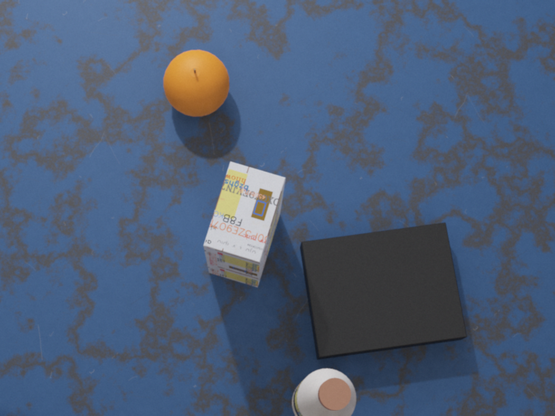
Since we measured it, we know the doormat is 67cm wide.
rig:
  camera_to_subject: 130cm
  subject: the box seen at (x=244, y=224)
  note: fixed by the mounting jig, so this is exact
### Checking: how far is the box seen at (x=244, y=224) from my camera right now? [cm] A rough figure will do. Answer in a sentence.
The z-distance from the camera to the box seen at (x=244, y=224) is 130cm.

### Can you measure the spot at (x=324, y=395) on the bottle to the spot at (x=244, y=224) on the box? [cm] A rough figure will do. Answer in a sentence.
The 3D distance between the spot at (x=324, y=395) on the bottle and the spot at (x=244, y=224) on the box comes to 25cm.

